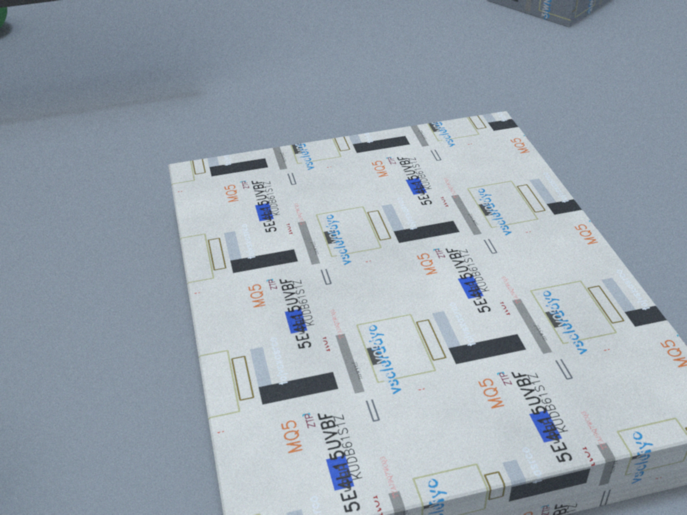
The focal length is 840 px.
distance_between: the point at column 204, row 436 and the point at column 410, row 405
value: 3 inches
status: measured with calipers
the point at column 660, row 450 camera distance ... 10 inches.
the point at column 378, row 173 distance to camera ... 14 inches.
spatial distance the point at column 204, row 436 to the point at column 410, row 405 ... 3 inches.
